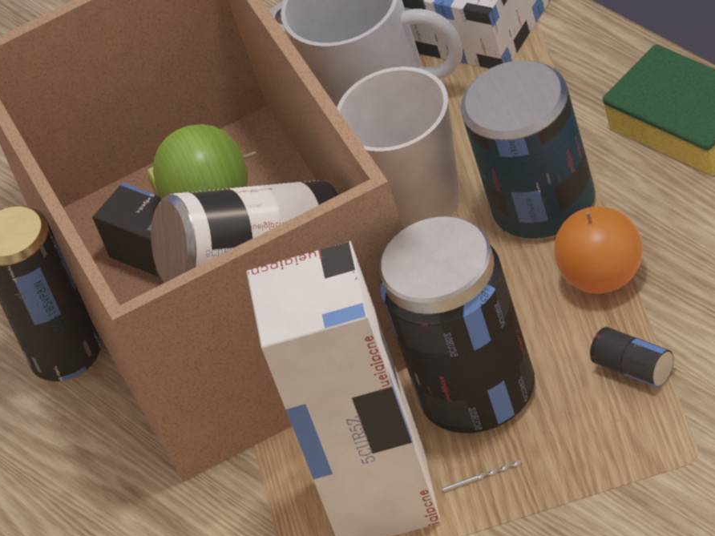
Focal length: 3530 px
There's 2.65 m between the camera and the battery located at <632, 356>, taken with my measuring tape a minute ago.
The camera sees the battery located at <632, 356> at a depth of 2.65 m.
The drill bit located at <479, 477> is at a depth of 2.64 m.
